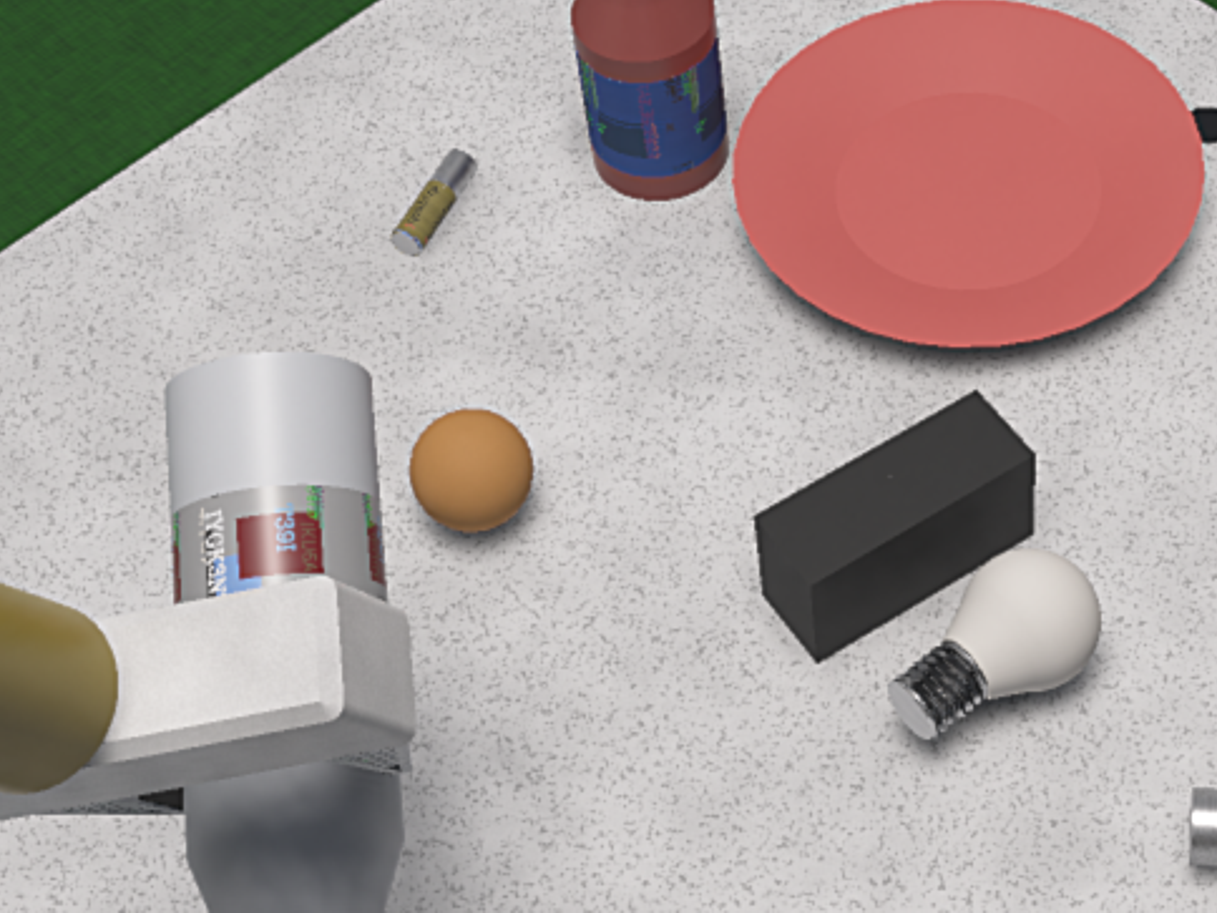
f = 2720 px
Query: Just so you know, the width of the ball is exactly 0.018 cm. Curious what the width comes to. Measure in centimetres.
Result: That 0.018 cm doesn't fit this picture. I'd estimate 4.4 cm.
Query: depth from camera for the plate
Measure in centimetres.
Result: 113.7 cm
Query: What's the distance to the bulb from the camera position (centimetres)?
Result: 94.6 cm
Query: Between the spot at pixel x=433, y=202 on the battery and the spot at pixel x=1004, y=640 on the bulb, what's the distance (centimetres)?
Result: 32.9 cm
